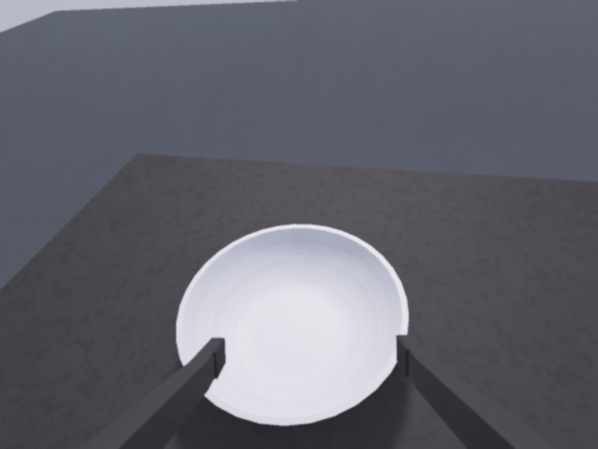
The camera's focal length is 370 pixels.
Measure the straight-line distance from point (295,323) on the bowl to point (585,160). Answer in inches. 72 inches
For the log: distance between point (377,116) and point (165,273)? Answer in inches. 74.9 inches
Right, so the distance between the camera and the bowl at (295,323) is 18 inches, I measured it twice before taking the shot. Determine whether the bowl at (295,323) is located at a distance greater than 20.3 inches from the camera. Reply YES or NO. NO
